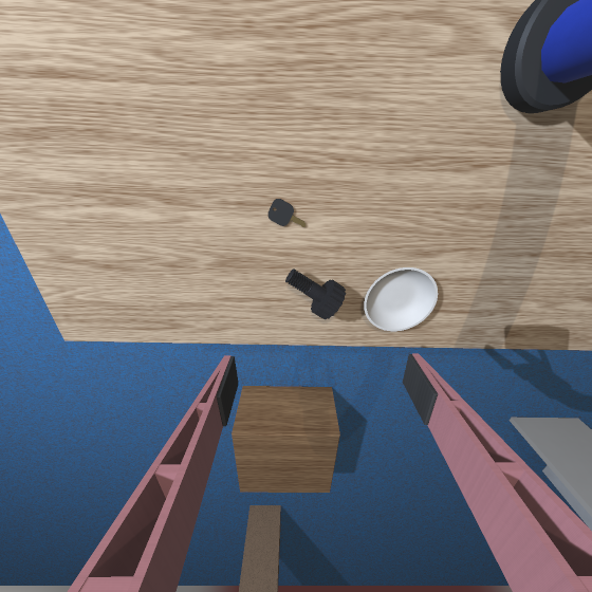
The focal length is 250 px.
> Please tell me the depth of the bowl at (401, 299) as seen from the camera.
roughly 331 millimetres
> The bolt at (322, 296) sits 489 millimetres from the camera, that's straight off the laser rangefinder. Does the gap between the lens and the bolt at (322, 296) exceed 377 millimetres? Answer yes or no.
yes
